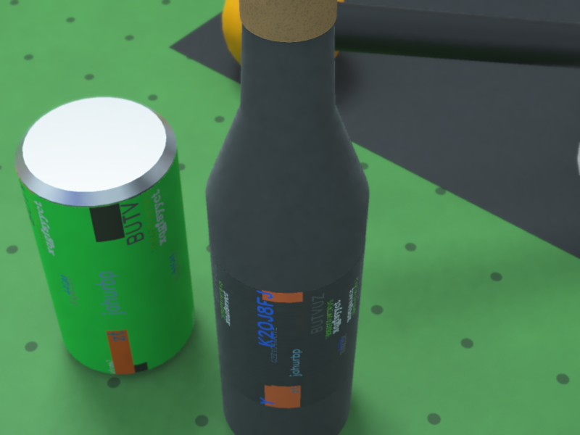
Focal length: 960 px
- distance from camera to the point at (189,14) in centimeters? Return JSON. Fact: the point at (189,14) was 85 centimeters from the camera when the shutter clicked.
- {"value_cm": 85}
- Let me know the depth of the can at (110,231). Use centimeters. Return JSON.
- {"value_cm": 48.8}
